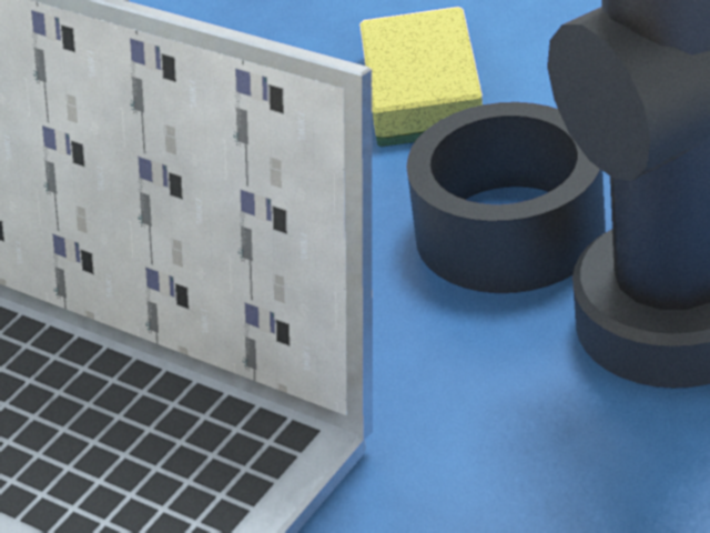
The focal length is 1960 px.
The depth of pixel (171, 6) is 125.1 centimeters.
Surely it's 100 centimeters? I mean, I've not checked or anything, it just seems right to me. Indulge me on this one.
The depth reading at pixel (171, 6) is 125.1 centimeters.
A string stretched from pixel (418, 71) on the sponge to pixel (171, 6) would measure 21.3 centimeters.
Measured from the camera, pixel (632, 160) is 84.8 centimeters away.
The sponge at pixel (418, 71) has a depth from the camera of 111.3 centimeters.
